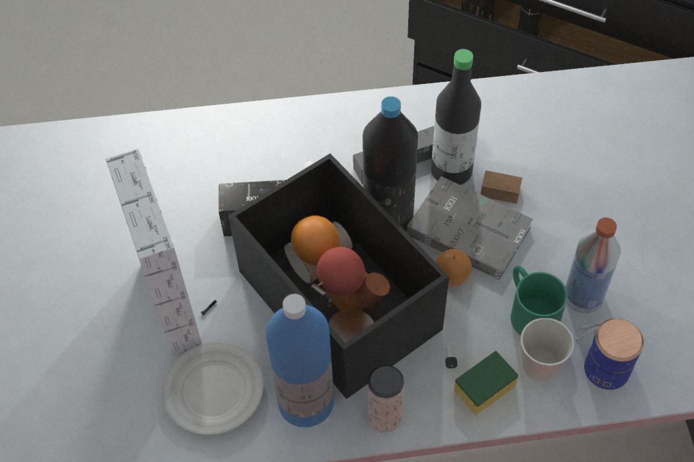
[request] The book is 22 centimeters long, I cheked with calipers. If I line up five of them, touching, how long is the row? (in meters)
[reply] 1.1 m
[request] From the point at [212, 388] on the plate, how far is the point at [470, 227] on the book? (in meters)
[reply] roughly 0.61 m
